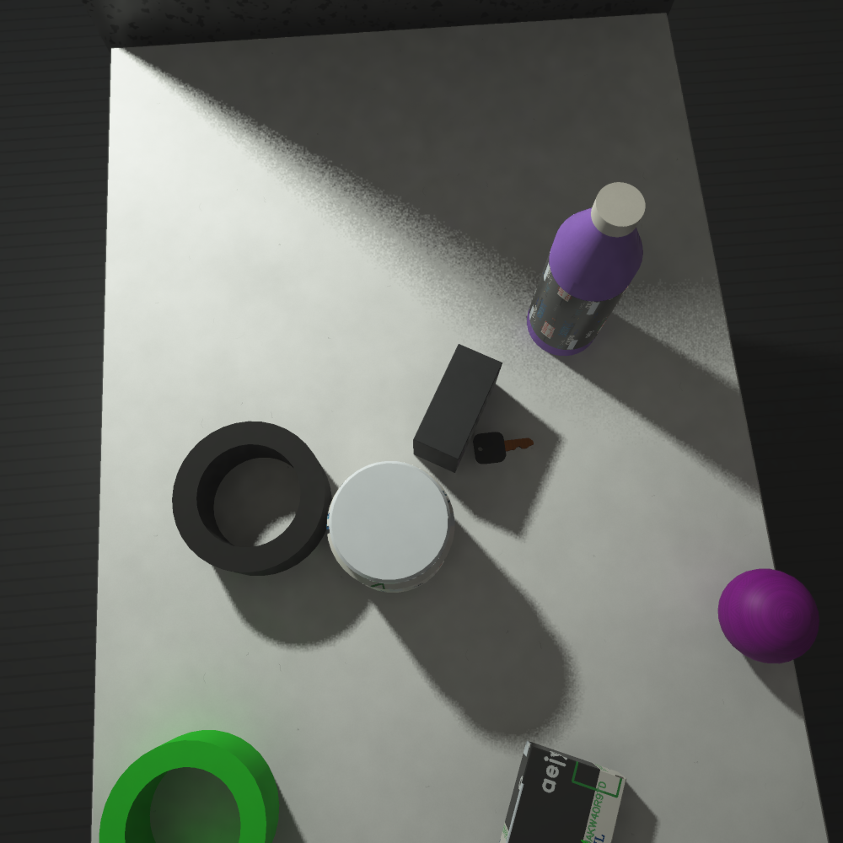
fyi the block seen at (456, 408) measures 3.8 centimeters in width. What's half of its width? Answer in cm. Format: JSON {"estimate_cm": 1.9}
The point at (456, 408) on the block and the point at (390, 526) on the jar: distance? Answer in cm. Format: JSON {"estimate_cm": 11.2}
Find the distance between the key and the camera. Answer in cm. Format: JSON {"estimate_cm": 60.9}
